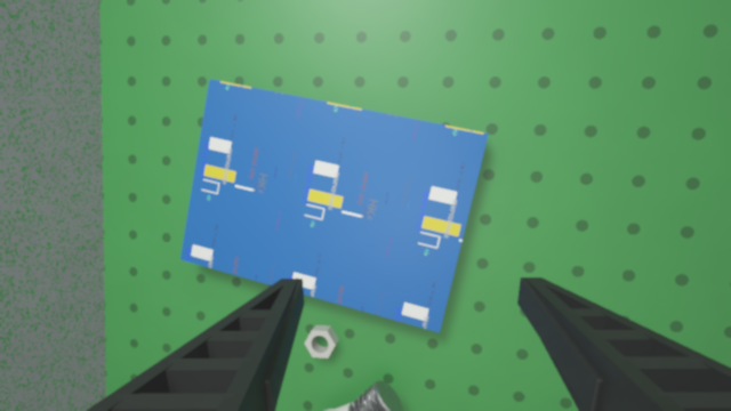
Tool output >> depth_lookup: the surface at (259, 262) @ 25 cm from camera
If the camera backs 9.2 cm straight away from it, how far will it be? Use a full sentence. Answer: That would be 34.2 cm.
